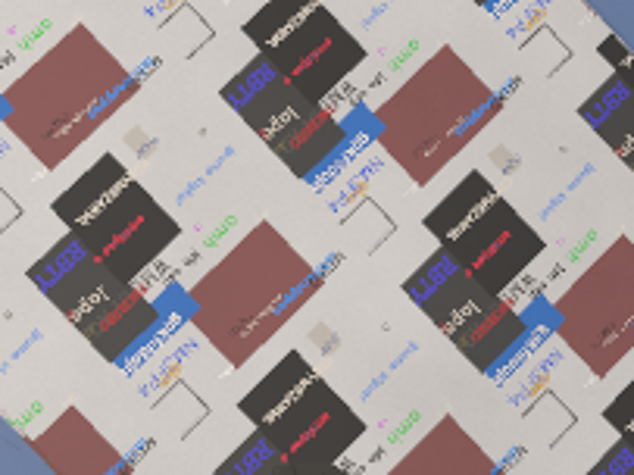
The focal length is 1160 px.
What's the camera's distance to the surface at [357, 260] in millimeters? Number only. 237
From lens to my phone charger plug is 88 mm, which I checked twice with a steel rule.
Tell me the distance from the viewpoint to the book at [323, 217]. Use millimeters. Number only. 236
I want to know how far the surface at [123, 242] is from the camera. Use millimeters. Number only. 222
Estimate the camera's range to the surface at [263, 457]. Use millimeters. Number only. 225
